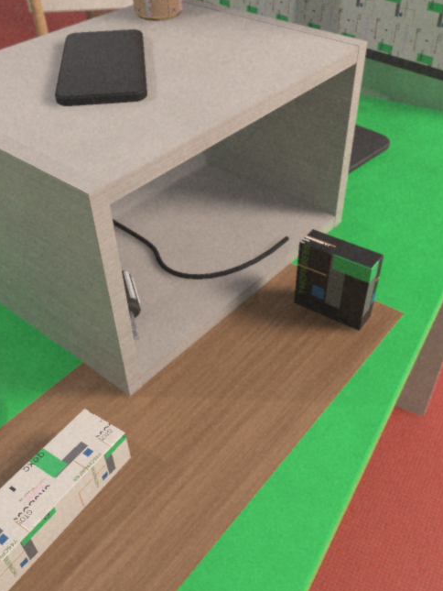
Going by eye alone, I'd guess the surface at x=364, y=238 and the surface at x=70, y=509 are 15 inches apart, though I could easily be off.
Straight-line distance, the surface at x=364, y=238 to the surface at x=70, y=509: 18.1 inches.
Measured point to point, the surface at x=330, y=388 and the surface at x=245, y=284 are 6 inches apart.
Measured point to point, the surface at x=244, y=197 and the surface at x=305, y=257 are 8 inches apart.
